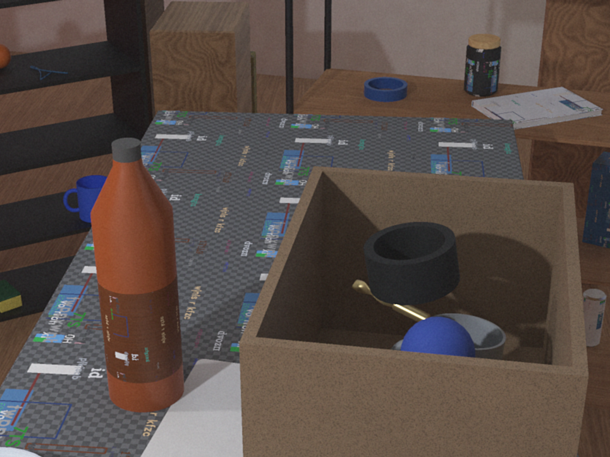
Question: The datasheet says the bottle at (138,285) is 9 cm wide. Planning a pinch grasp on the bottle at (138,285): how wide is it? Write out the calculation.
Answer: Real span = 9.0 cm (your figure)
Answer: 9.0 cm
